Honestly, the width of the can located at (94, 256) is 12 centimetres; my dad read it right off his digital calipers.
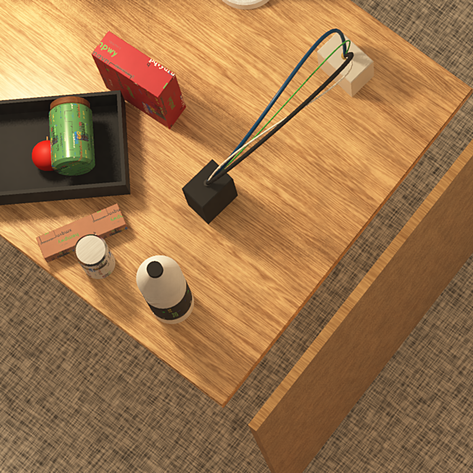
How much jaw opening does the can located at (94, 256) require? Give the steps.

Actual size: about 12.0 cm (from the question)
No estimate is needed, so the answer is 12.0 cm.
